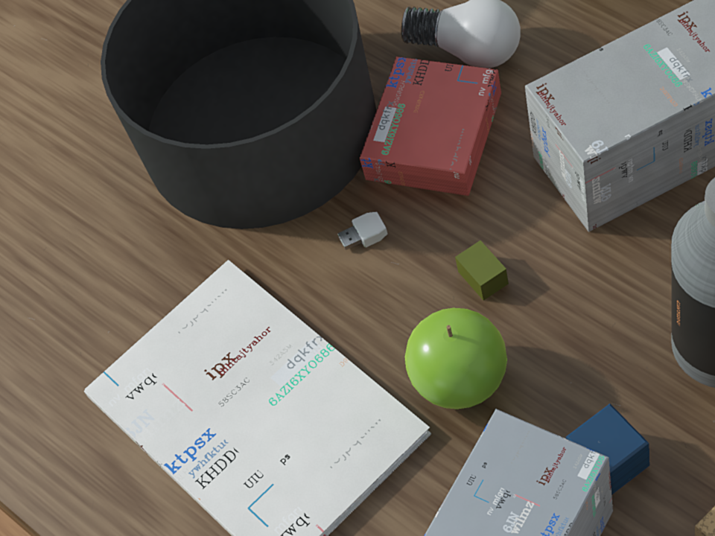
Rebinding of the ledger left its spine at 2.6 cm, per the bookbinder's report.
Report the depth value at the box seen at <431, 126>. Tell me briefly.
Roughly 103.9 cm from the viewpoint.

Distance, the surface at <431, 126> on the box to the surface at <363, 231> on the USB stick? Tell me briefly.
My estimate is 8.3 cm.

